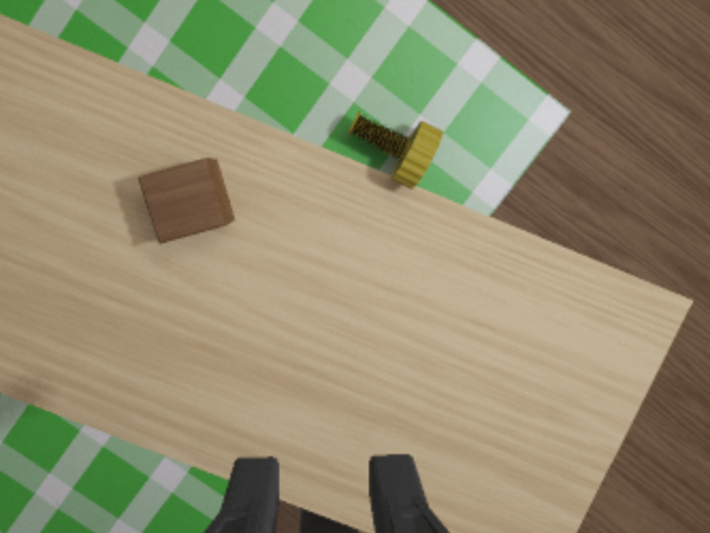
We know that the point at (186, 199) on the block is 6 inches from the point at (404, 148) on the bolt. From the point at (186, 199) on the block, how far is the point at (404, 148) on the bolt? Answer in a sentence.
The direct distance between the point at (186, 199) on the block and the point at (404, 148) on the bolt works out to 6 inches.
